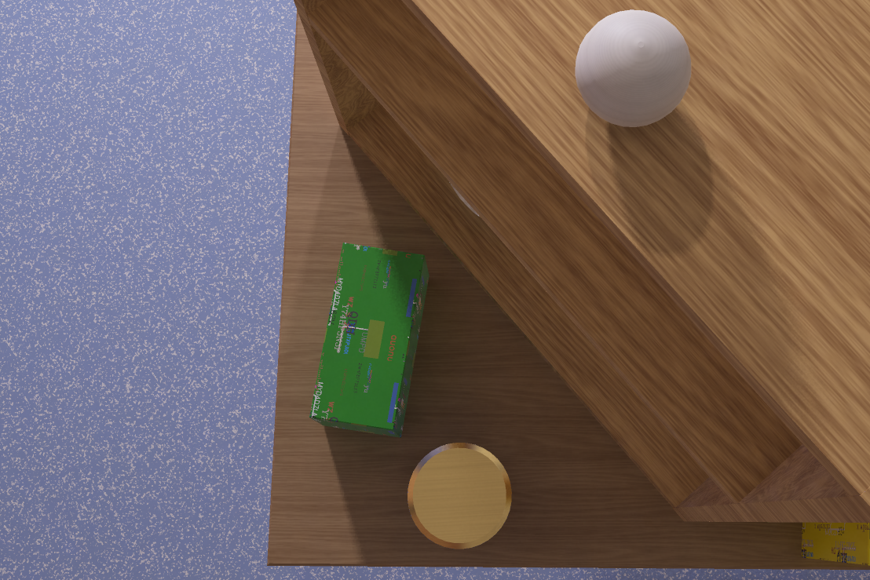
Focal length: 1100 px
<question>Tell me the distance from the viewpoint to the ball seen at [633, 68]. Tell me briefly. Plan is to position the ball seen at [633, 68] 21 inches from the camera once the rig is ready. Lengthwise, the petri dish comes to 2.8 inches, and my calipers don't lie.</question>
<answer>The ball seen at [633, 68] sits about 17.1 inches away.</answer>
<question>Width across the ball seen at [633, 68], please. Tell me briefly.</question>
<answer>Close to 1.8 inches.</answer>
